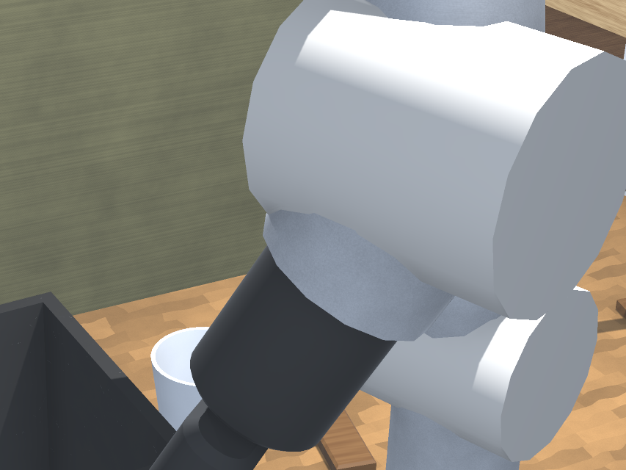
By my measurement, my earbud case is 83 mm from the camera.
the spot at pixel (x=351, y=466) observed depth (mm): 1153
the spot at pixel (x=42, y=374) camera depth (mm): 1048
